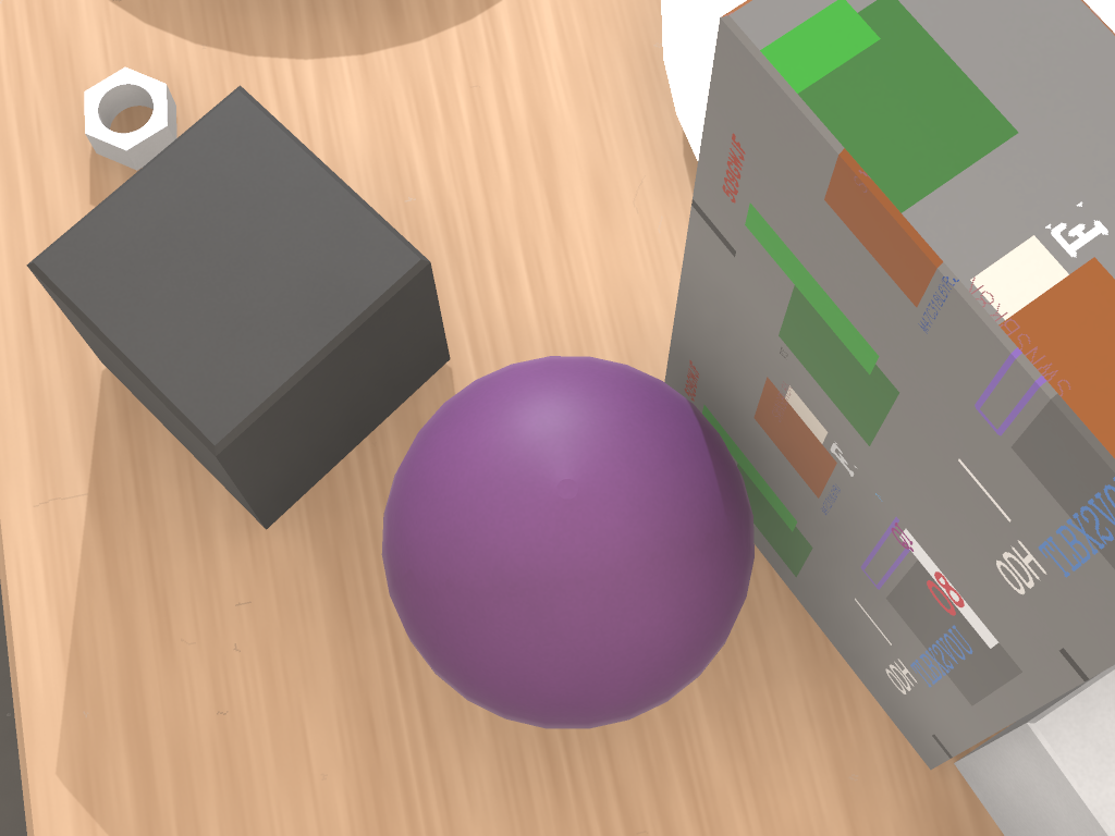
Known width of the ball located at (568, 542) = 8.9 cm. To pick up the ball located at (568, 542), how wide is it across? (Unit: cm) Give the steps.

Physical size ≈ 8.9 cm (given)
There's nothing to calculate: the width is 8.9 cm.
